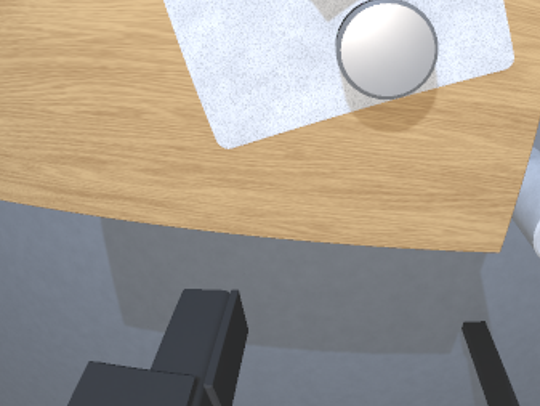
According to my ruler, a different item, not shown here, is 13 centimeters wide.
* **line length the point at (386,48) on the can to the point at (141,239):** 149.8 centimeters.
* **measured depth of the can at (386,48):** 31.4 centimeters.
